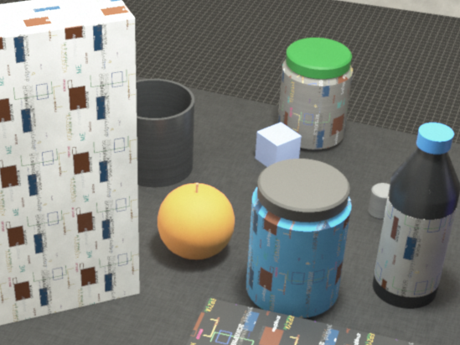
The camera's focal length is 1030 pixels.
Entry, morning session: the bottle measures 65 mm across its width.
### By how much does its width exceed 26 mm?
39 mm

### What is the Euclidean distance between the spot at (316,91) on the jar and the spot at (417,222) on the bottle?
~293 mm

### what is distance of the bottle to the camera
~977 mm

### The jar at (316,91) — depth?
~1203 mm

